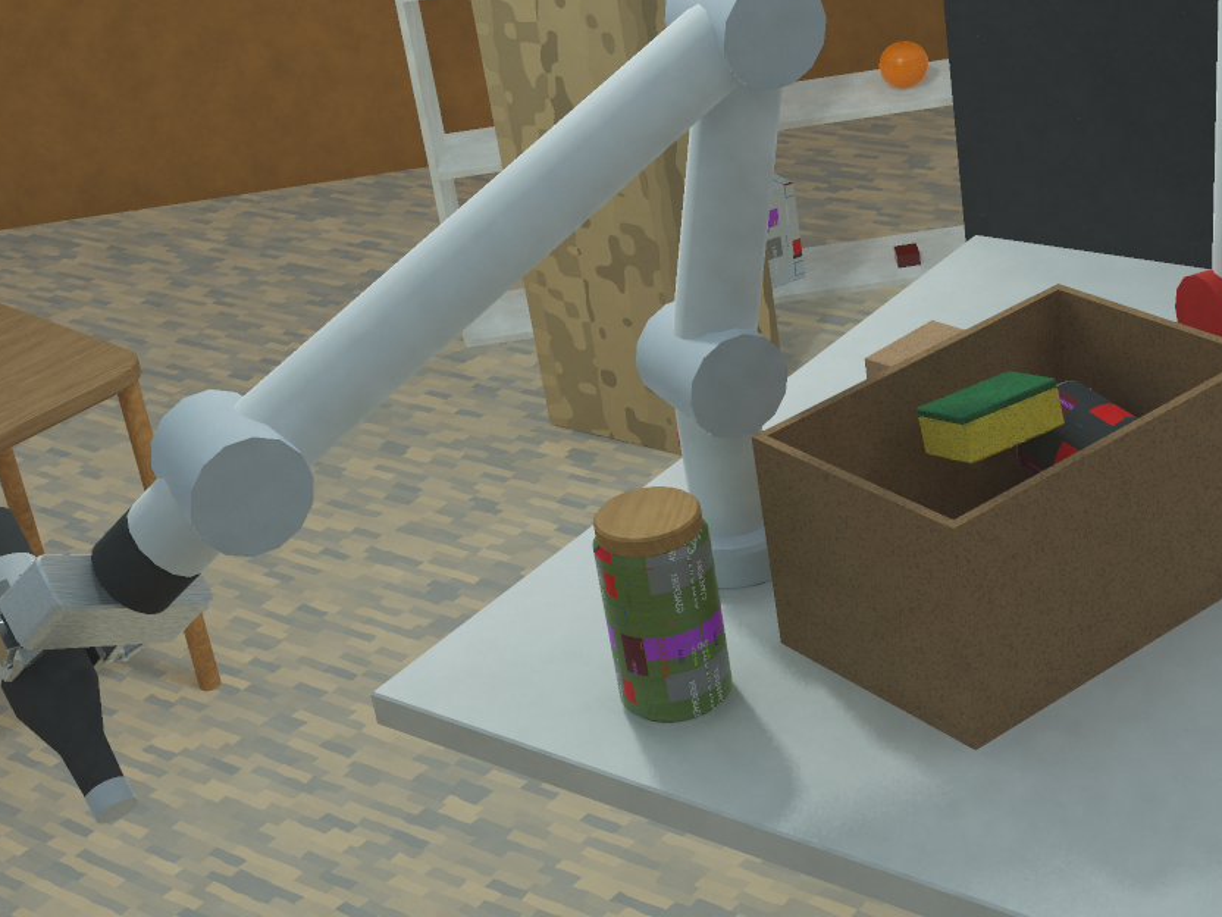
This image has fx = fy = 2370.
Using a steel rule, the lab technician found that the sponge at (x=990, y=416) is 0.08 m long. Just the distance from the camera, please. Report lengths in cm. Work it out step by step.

Real size = 8.0 cm, as given
Opposite edges: (924, 443), (1056, 390)
Apparent size = √((1056 − 924)² + (443 − 390)²) = 142 px
Depth = focal length × real size / apparent size = 2370 × 8.0 / 142 = 133.5 cm
